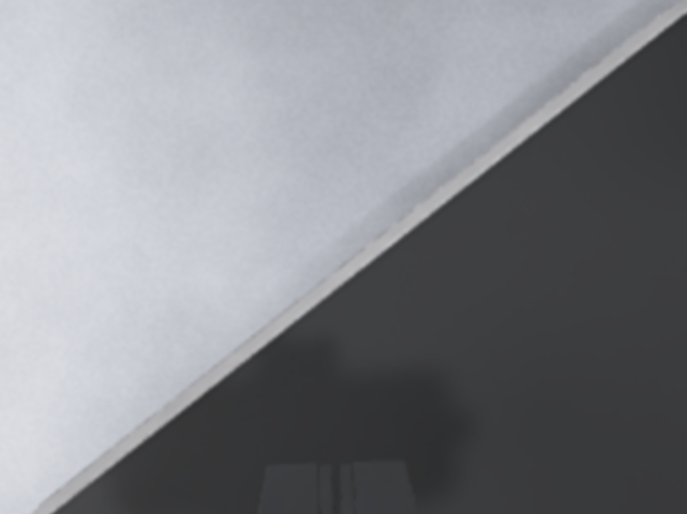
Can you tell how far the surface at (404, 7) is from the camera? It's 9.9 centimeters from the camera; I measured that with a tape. 9.9 centimeters
